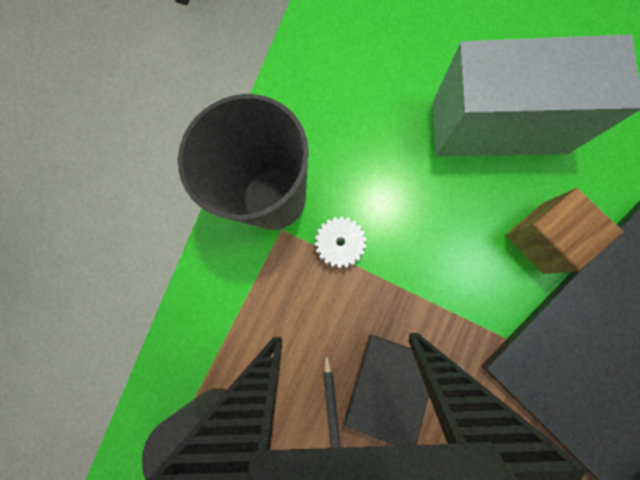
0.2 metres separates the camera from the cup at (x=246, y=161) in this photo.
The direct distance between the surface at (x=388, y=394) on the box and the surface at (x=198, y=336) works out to 0.122 metres.
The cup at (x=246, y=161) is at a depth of 0.2 metres.
